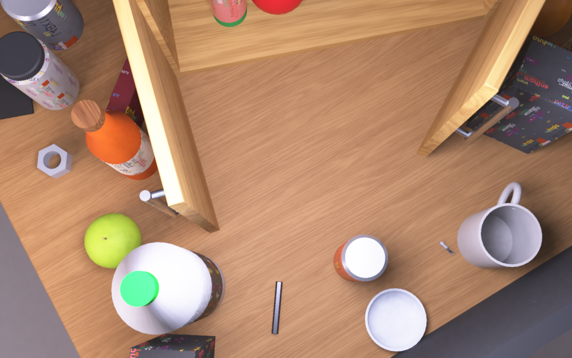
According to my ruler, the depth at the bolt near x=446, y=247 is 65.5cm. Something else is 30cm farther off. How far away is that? 95.5cm
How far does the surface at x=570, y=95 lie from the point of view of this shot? 53.8cm
